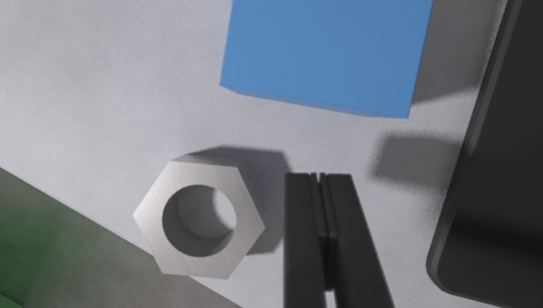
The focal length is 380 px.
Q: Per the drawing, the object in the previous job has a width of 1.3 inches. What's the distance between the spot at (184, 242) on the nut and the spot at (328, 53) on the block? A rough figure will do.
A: Roughly 3 inches
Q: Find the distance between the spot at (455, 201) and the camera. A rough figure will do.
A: Roughly 5 inches
